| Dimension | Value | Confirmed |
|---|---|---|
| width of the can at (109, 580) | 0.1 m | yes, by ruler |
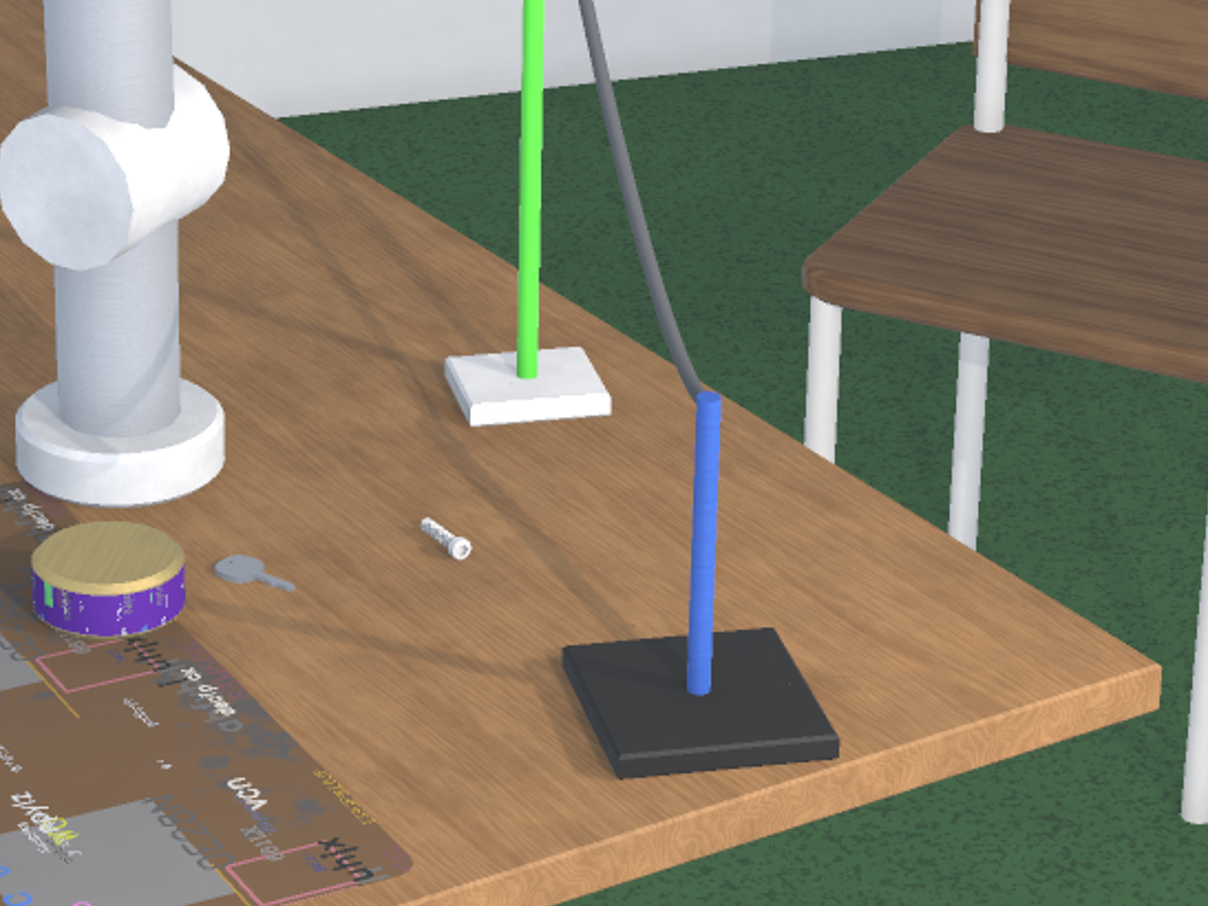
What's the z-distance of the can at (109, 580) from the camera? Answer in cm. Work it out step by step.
Physical size: about 10.0 cm, as given
Endpoints: (34, 581), (184, 581)
Apparent size = 184 - 34 = 150 px
Focal length: about 4630 px
Distance from the camera = focal length * physical size / apparent size = 4630 * 10.0 / 150 = 308.7 cm
